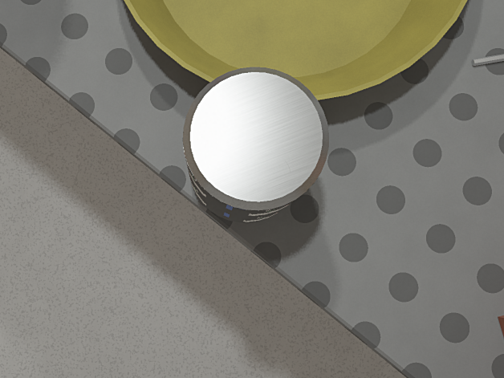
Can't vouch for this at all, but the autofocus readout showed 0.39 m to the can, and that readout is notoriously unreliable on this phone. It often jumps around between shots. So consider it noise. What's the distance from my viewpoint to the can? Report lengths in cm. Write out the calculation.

Real size ≈ 7.4 cm
Opposite edges: (189, 174), (321, 108)
Apparent size = sqrt((321 - 189)^2 + (174 - 108)^2) = 148 px
Focal length ≈ 650 px
Distance from the camera = focal length * real size / apparent size = 650 * 7.4 / 148 = 32.5 cm
